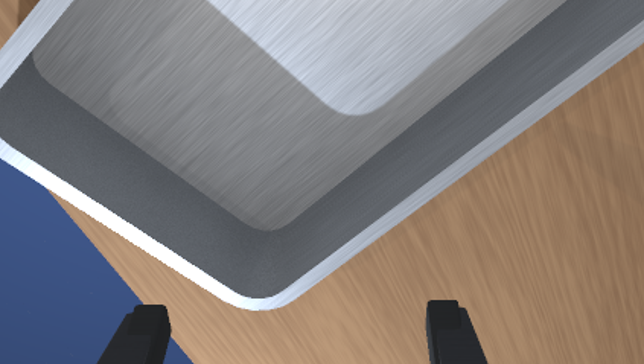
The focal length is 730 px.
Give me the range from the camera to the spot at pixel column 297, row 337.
about 42.2 centimeters
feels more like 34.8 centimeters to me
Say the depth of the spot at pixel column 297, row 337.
about 42.2 centimeters
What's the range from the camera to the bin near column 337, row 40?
about 30.9 centimeters
